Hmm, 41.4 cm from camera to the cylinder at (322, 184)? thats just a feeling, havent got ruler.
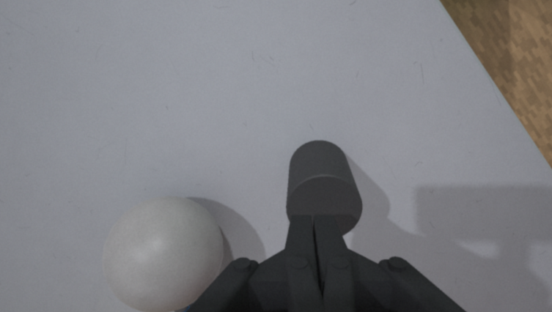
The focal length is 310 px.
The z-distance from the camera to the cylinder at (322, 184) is 12.4 cm.
